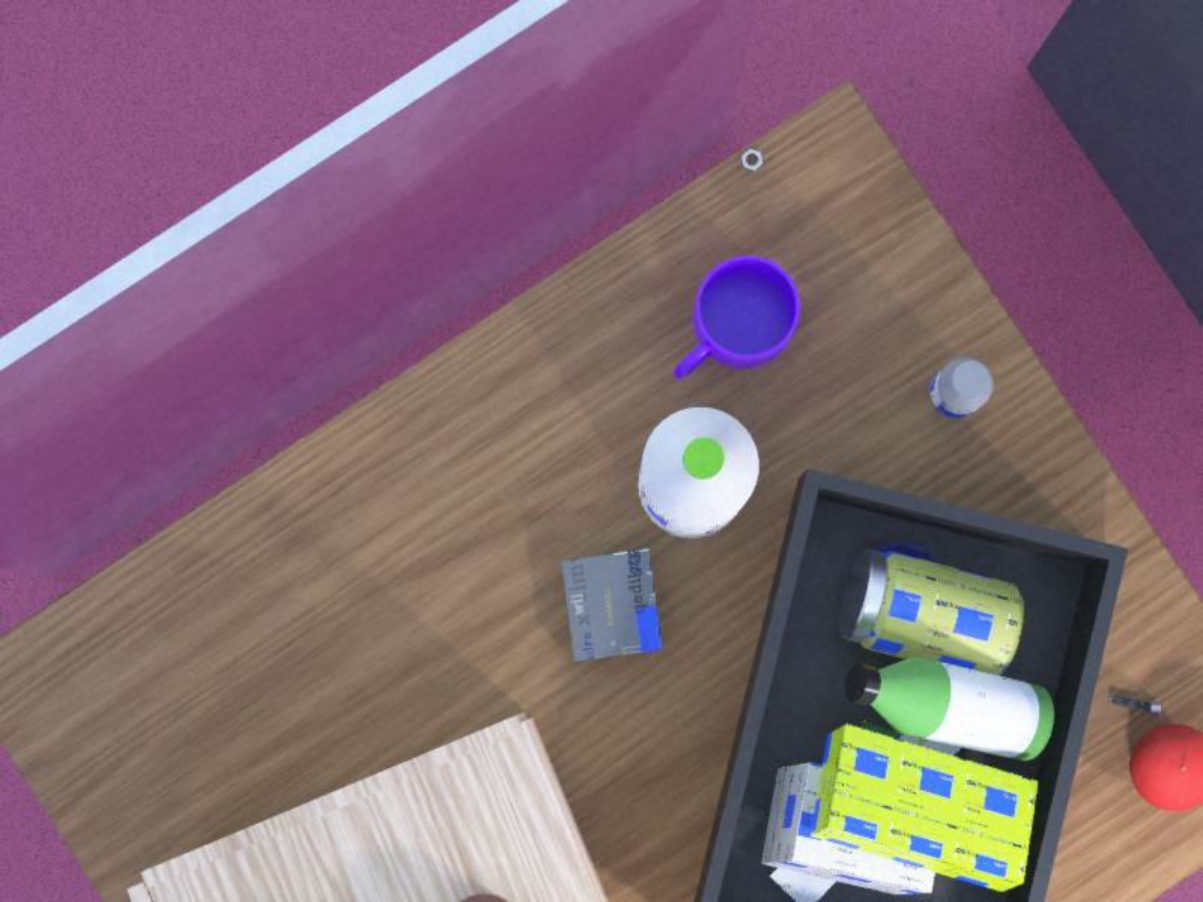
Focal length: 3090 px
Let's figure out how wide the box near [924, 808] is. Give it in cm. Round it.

9

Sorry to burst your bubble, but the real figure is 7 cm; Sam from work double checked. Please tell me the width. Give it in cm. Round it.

7

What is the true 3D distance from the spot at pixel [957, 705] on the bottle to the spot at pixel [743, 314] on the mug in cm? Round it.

30

